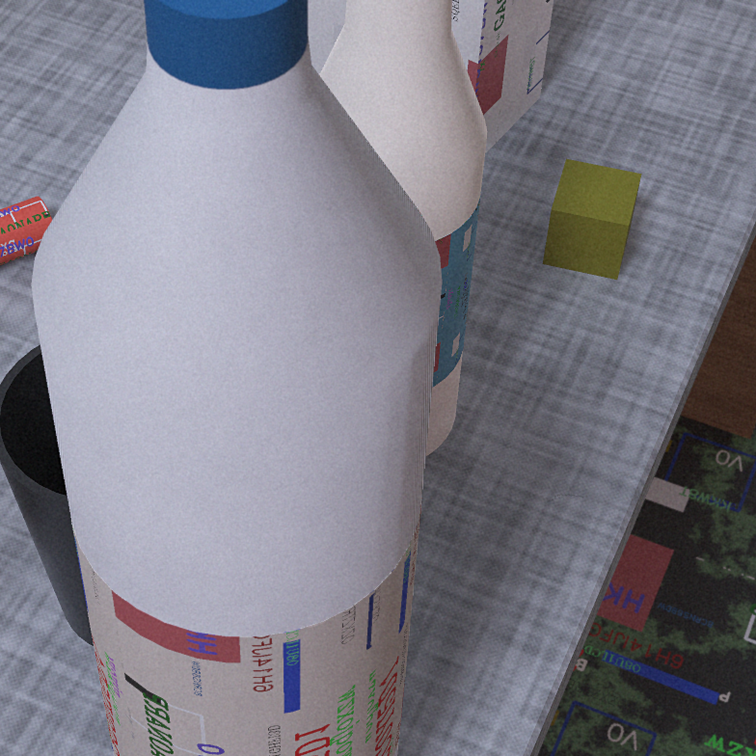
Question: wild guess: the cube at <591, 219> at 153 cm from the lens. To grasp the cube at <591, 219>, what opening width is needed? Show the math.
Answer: Depth: about 66.0 cm
Opposite edges: (551, 210), (630, 227)
Apparent size = sqrt((630 - 551)^2 + (227 - 210)^2) = 81 px
Focal length: about 1680 px
Actual size = depth * apparent size / focal length = 66.0 * 81 / 1680 = 3.2 cm
